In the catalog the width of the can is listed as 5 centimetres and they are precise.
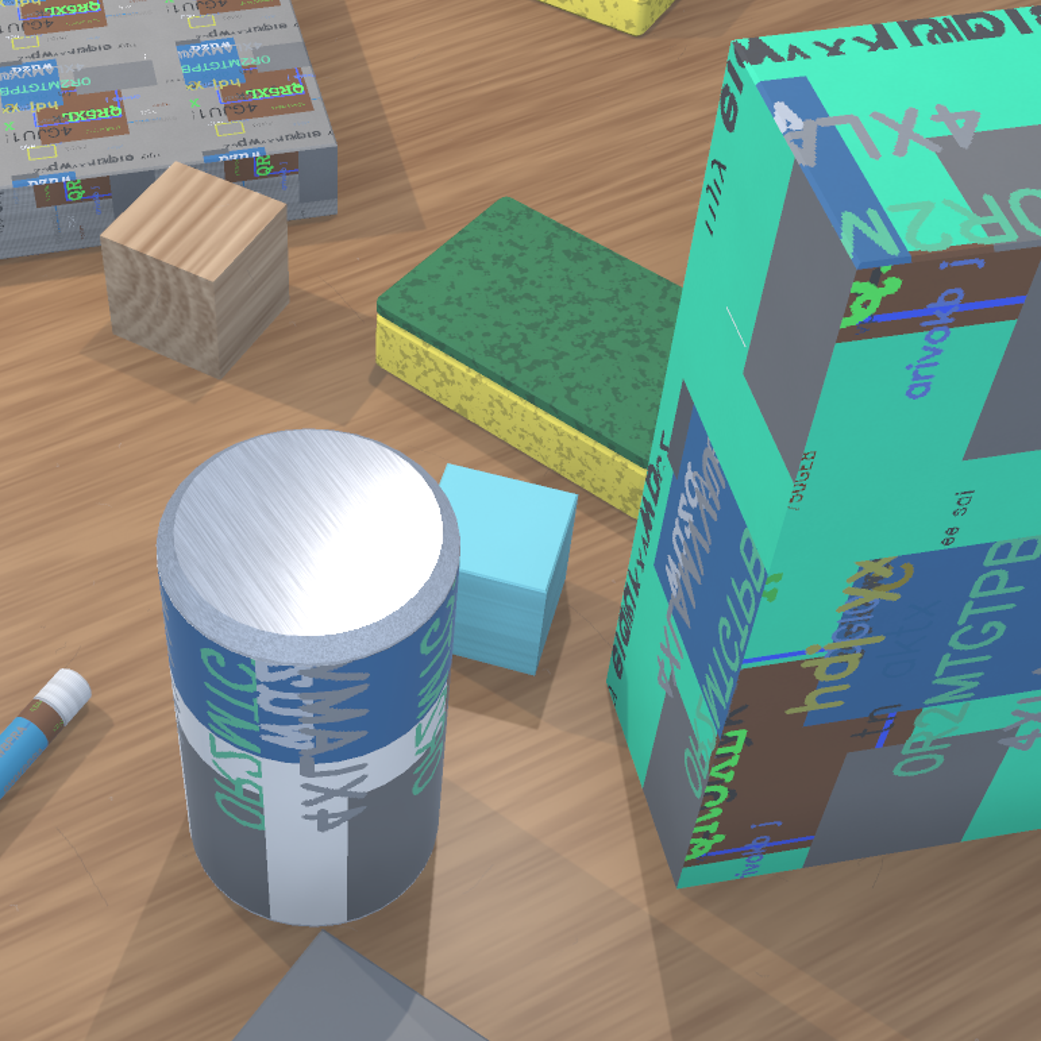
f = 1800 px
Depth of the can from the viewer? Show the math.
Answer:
Real span = 5.0 cm (given)
Opposite edges: (172, 677), (450, 677)
Apparent span = 450 − 172 = 278 px
Depth = focal length × real span / apparent span = 1800 × 5.0 / 278 = 32.4 cm
